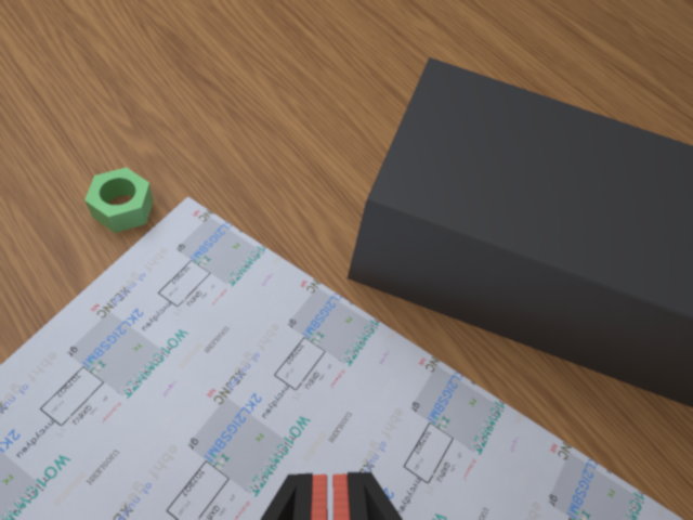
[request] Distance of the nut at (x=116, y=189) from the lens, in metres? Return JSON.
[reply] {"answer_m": 0.282}
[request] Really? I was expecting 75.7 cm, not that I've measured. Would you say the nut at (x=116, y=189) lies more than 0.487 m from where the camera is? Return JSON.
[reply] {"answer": false}
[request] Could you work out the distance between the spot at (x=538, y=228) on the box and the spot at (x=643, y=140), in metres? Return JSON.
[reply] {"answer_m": 0.08}
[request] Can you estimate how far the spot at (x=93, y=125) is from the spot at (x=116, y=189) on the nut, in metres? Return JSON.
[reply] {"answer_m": 0.051}
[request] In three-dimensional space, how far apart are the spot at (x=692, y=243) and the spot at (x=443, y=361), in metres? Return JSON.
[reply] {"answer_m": 0.113}
